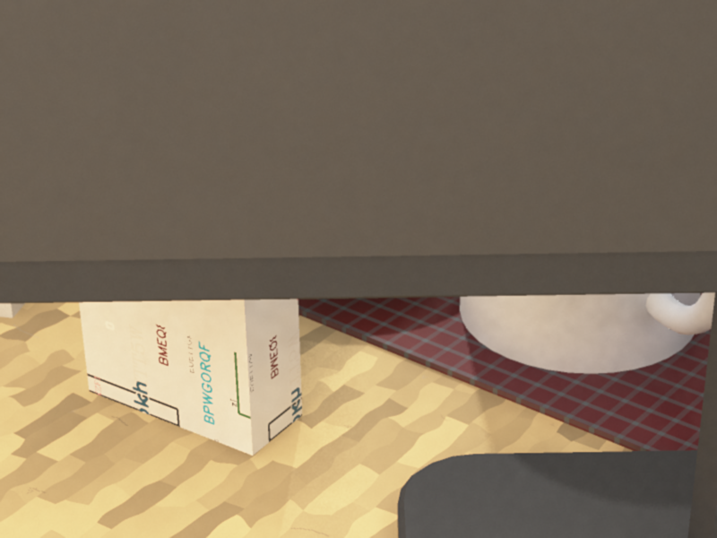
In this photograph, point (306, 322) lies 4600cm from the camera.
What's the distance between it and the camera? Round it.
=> 4600cm can't be right. It looks like about 58cm.
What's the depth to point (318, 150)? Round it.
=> around 34cm
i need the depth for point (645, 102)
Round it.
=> around 34cm
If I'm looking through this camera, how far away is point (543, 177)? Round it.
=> around 35cm
